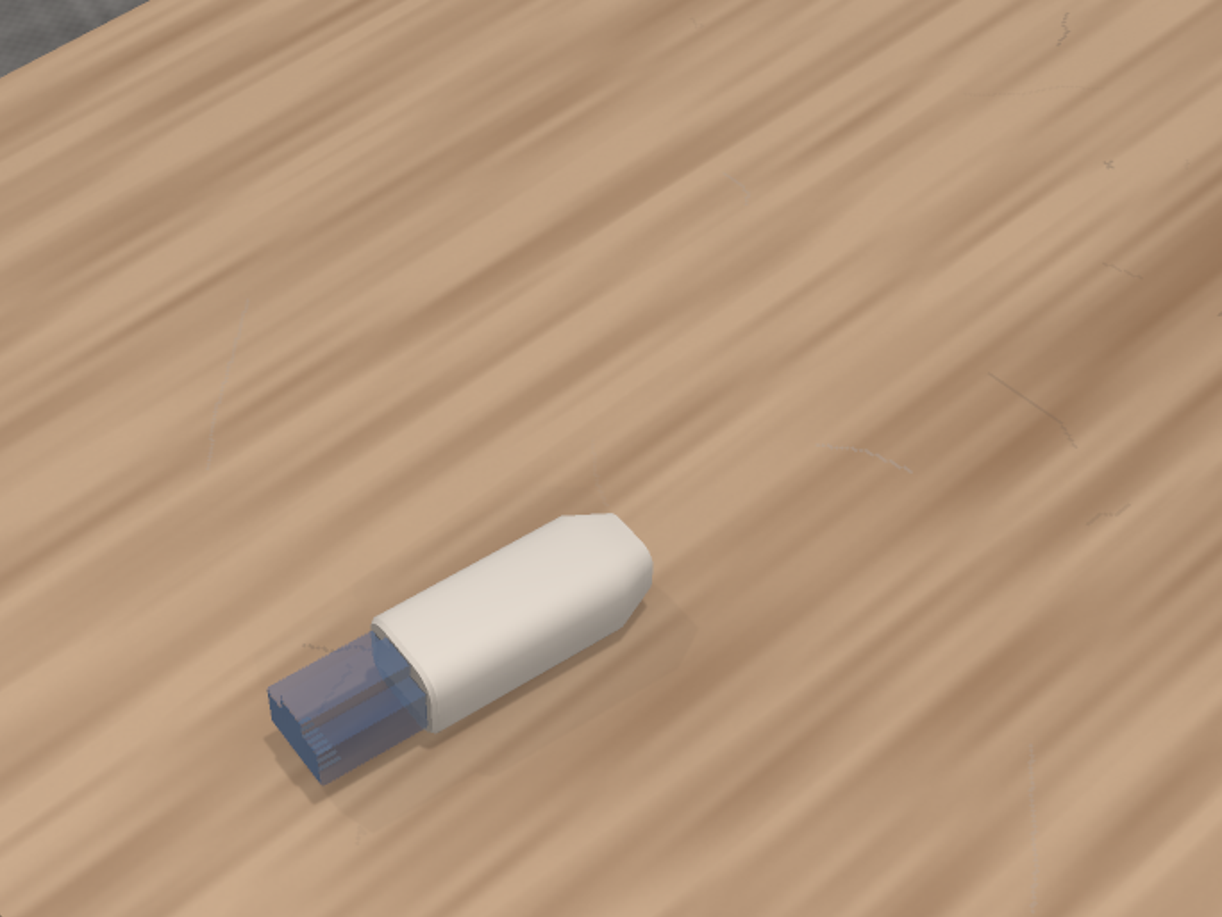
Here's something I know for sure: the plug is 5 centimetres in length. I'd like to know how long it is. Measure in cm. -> 5 centimetres
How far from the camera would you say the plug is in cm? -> 26 centimetres
